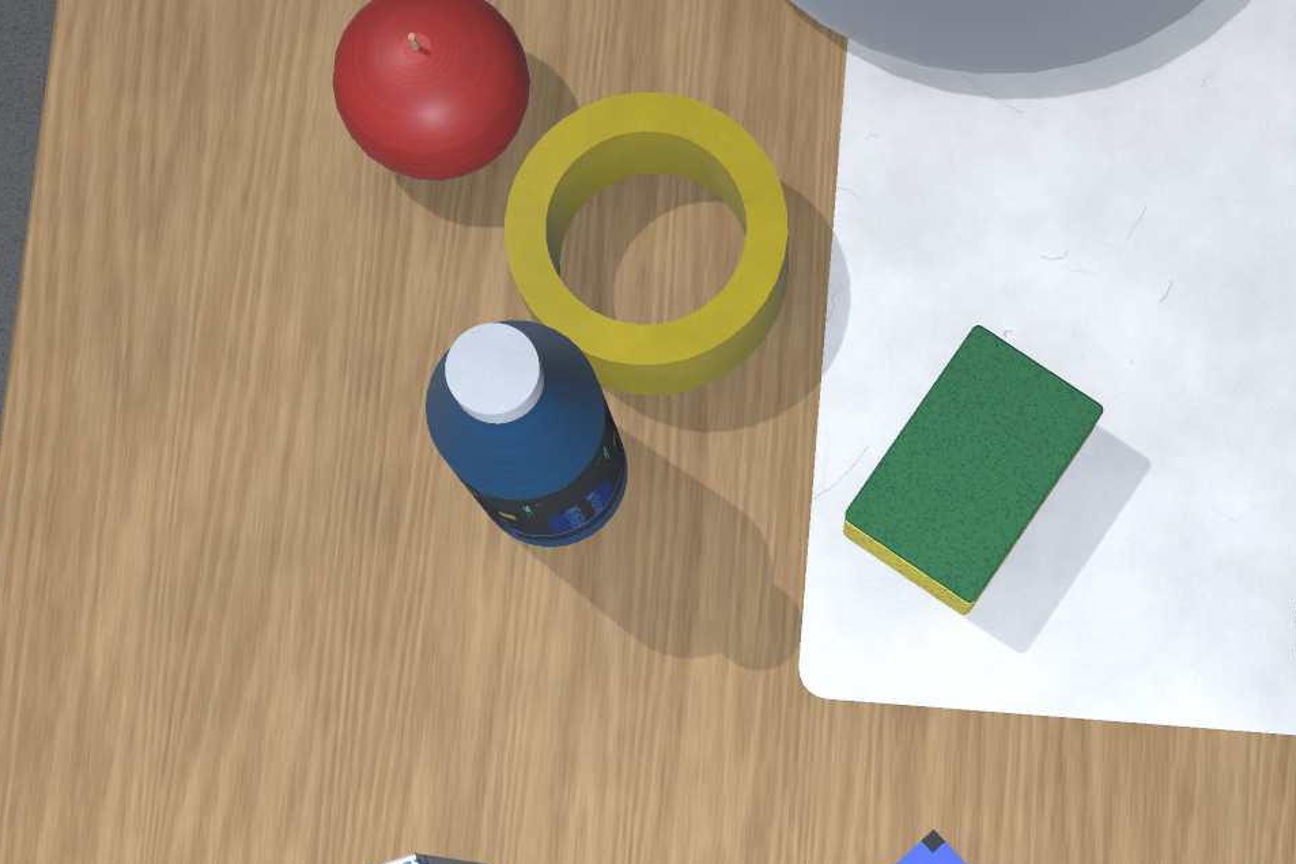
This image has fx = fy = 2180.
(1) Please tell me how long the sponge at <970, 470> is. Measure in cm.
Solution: Roughly 9.4 centimeters at its longest.
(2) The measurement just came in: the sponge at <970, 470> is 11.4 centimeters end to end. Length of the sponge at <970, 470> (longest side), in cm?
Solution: 11.4 centimeters.
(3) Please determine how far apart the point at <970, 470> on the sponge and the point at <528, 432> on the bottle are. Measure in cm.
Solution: I get 22 centimeters.
